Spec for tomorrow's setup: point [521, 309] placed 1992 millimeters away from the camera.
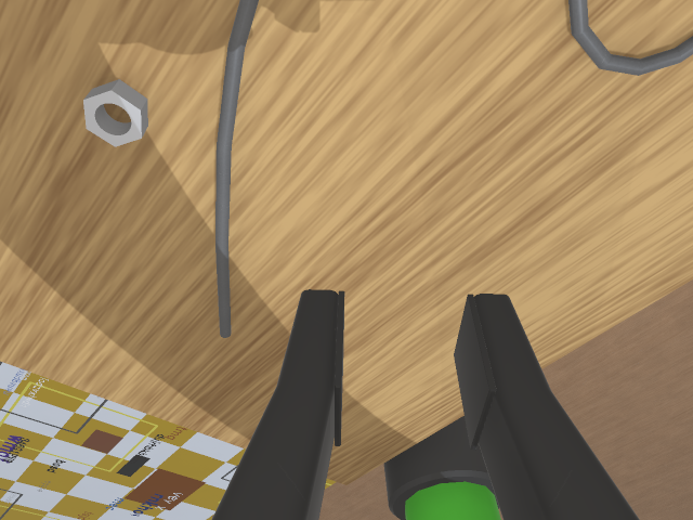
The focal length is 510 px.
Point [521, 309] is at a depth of 276 millimeters.
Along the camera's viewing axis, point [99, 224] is 226 millimeters out.
